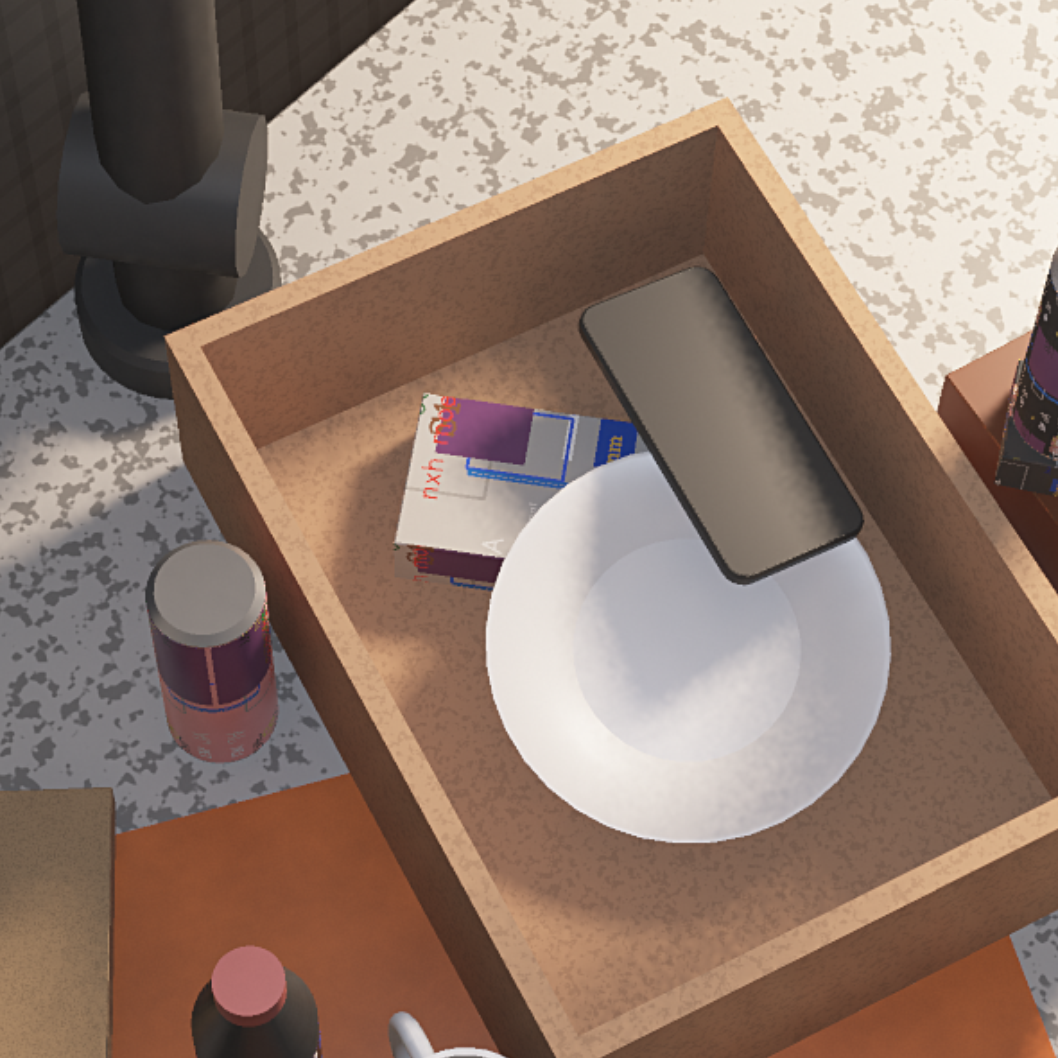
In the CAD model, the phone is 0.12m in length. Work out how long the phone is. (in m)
0.12m.
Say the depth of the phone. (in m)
That's 1.24m.
